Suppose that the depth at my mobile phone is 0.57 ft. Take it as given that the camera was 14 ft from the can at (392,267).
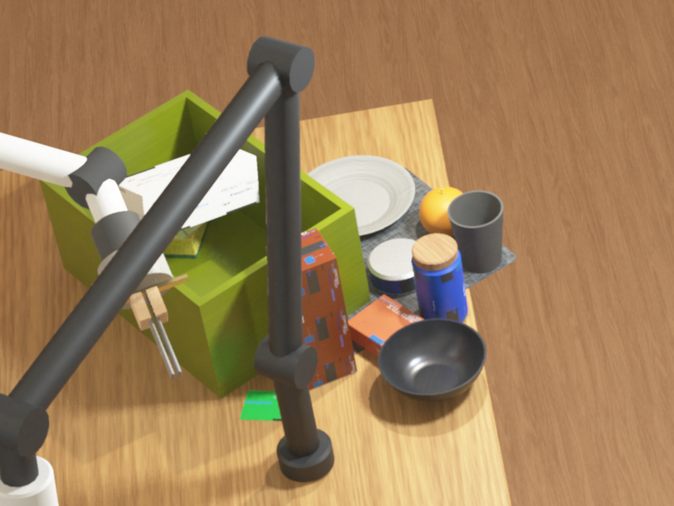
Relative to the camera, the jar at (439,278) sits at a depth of 14 ft.
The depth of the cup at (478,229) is 14 ft.
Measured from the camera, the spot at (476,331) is 13 ft away.
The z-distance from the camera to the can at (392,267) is 14 ft.
